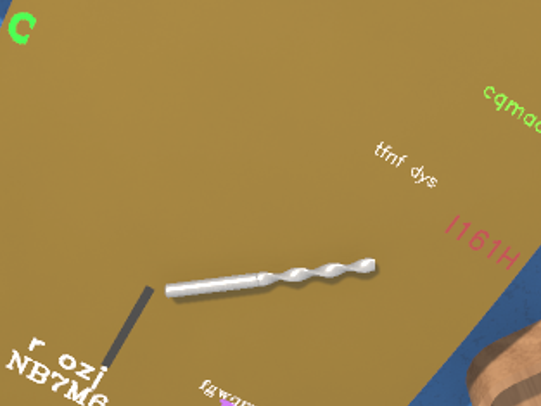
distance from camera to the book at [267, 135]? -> Roughly 169 millimeters
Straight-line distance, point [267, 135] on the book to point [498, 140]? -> Roughly 53 millimeters
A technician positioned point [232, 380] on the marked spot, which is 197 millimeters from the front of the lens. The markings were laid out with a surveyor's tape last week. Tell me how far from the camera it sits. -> 197 millimeters
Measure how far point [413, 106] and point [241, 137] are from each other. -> Roughly 39 millimeters
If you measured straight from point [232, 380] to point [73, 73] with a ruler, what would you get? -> Roughly 90 millimeters
